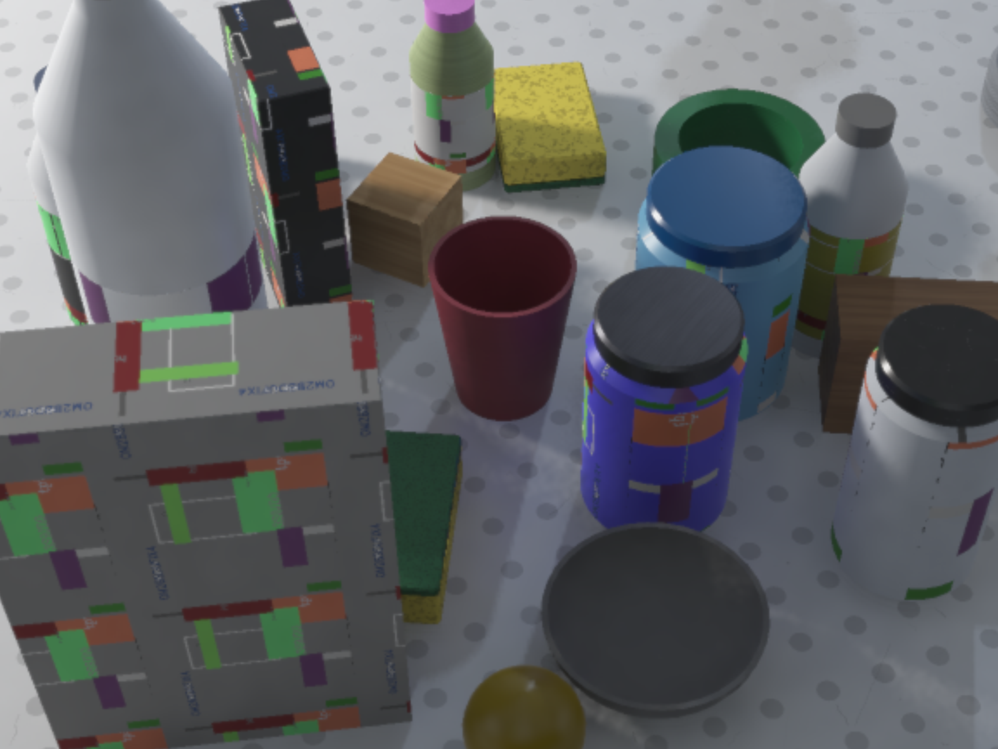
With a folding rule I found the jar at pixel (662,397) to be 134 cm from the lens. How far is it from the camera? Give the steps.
Depth = 134.0 cm, as given
No estimate is needed, so the answer is 134.0 cm.
